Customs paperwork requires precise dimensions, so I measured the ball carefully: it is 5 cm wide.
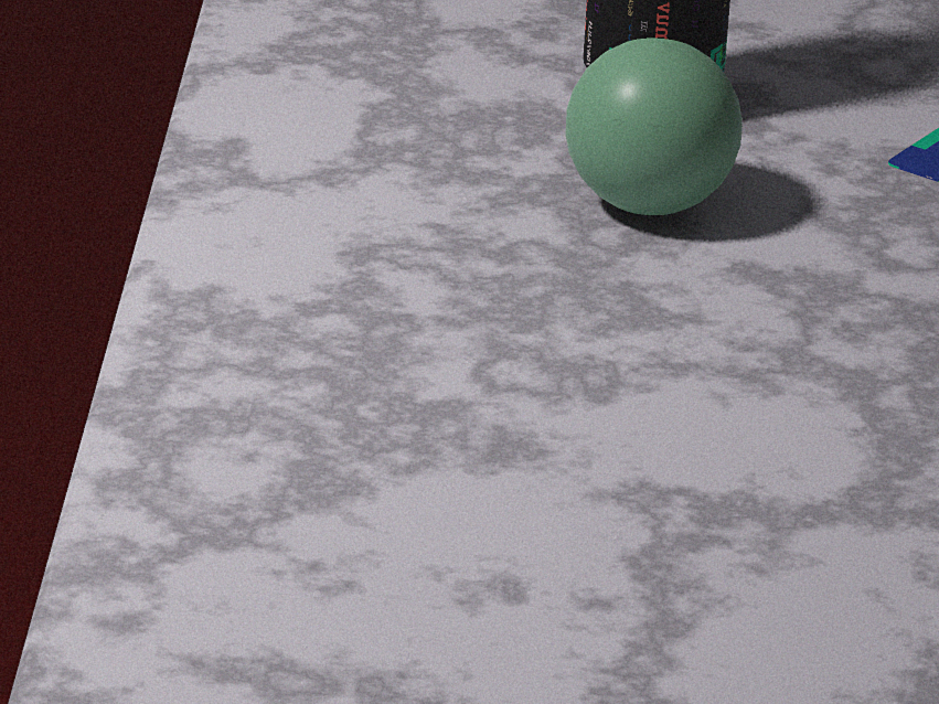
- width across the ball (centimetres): 5
